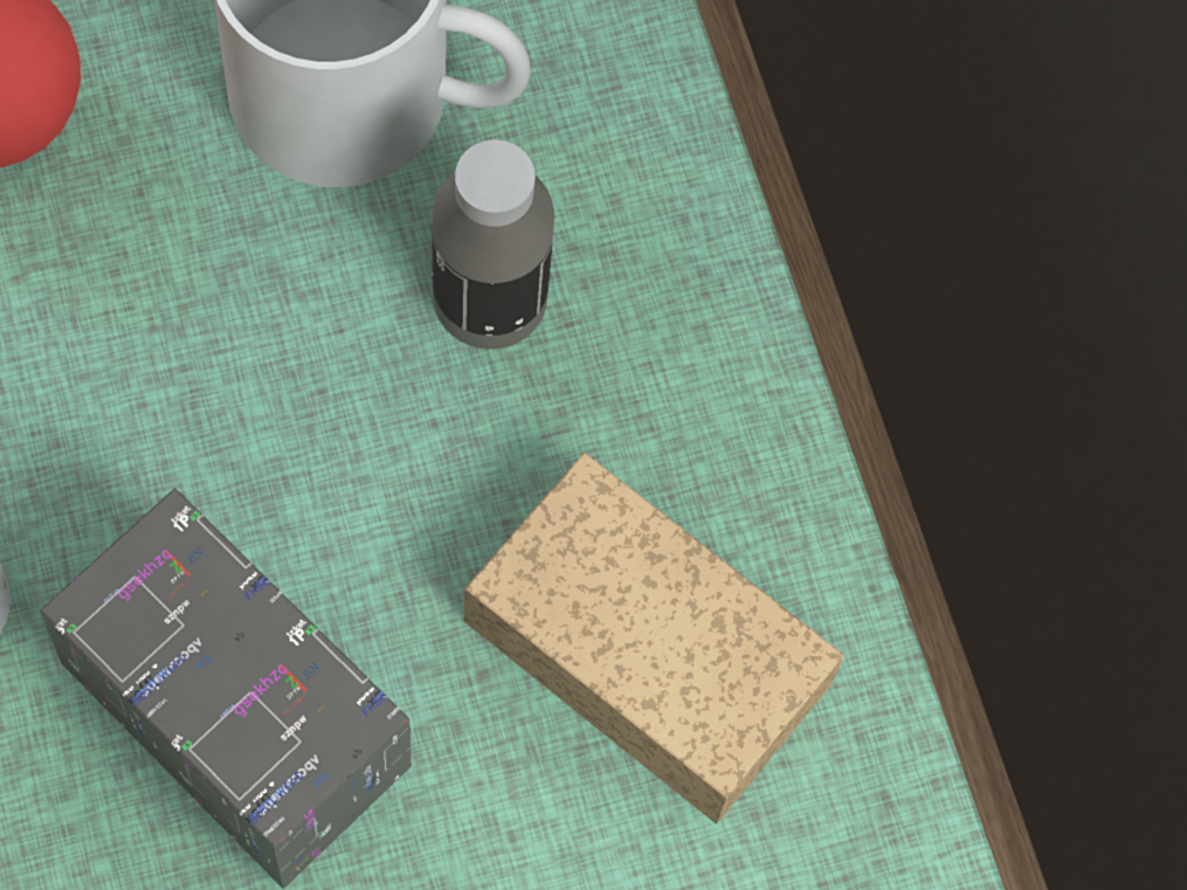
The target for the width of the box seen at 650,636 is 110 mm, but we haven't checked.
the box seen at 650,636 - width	81 mm.
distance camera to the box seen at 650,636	1198 mm.
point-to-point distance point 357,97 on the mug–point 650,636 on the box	241 mm.
